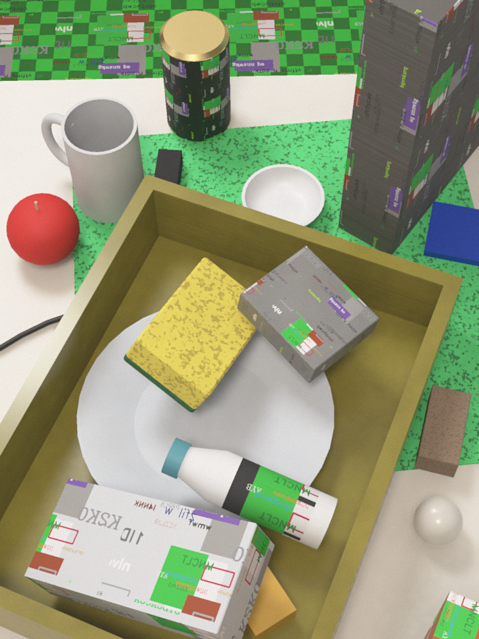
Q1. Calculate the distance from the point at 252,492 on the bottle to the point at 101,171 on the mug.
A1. ~337 mm

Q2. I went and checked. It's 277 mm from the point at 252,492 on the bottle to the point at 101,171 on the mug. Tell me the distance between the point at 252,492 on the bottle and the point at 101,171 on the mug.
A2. 277 mm

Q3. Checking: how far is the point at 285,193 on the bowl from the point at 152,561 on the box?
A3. ~347 mm

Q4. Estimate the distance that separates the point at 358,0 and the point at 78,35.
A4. ~467 mm

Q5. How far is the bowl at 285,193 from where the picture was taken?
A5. ~861 mm

